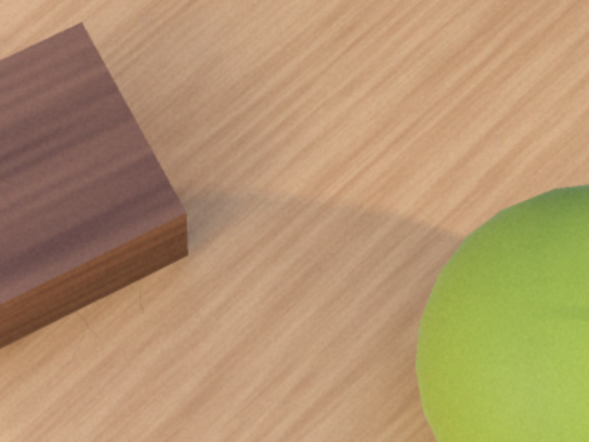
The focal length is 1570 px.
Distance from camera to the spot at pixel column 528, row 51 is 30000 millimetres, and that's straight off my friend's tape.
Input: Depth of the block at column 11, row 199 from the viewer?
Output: The depth is 311 millimetres.
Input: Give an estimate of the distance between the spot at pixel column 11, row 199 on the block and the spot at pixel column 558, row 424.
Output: My estimate is 116 millimetres.
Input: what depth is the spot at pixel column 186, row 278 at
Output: Approximately 337 millimetres.
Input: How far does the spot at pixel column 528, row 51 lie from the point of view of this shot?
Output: I think there's been a mix-up: it looks like 359 millimetres, not 30000 millimetres.
